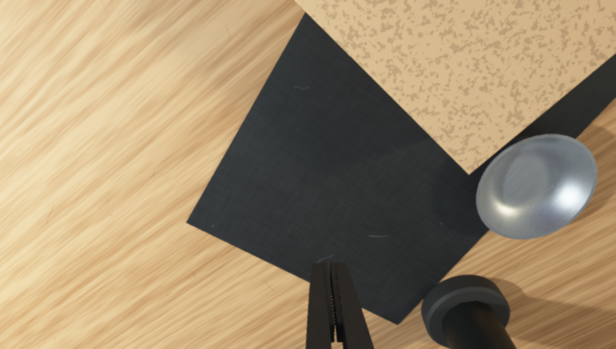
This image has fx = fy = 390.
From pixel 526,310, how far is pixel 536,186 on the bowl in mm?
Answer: roughly 162 mm
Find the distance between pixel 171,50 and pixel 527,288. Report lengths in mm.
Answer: 430 mm or so.
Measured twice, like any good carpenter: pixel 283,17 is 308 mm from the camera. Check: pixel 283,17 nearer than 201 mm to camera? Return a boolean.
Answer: False
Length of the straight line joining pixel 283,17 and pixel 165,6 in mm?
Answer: It comes to 92 mm.
